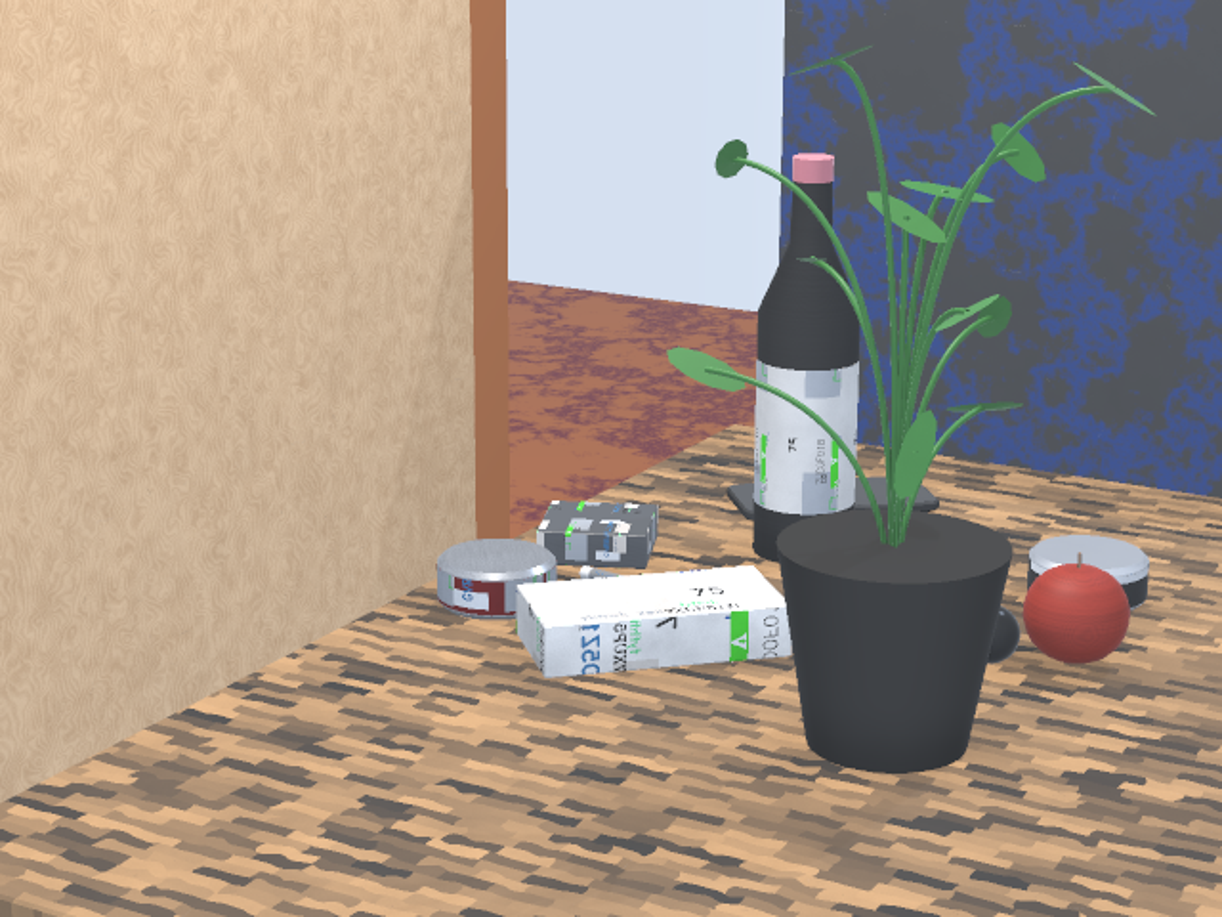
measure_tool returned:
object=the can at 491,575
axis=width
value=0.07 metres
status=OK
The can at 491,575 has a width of 0.07 metres.
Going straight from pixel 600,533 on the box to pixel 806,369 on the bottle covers 0.17 metres.
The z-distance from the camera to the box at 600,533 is 1.57 metres.
